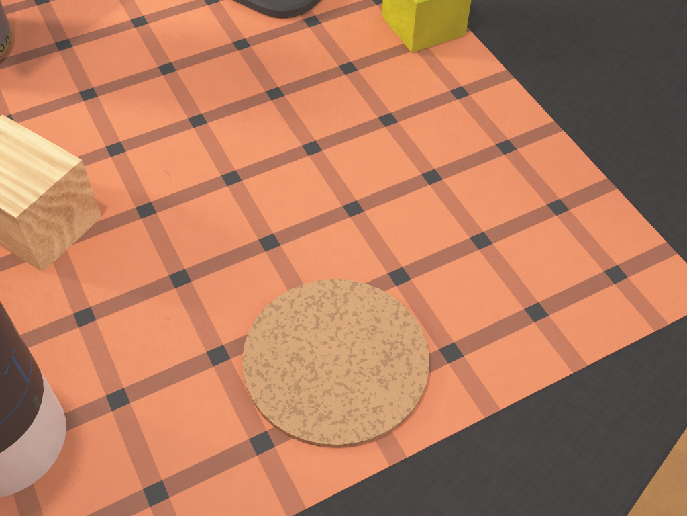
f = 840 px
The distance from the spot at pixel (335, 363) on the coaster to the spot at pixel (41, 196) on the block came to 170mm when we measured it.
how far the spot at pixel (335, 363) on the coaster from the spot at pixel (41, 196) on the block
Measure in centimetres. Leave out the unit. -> 17
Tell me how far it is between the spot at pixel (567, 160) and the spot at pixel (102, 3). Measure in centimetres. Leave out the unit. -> 33.4
